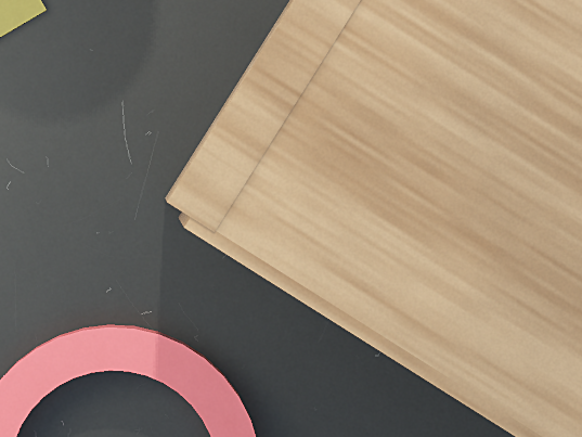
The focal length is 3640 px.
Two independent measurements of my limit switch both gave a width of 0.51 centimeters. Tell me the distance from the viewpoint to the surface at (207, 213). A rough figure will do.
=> approximately 103 centimeters
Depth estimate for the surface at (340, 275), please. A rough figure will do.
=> approximately 103 centimeters
